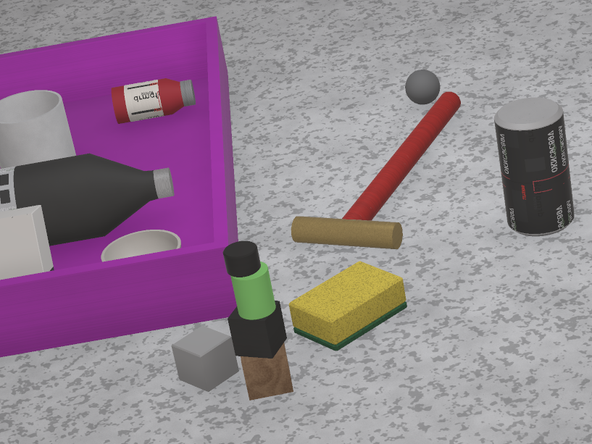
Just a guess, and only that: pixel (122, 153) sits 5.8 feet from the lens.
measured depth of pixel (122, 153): 7 feet
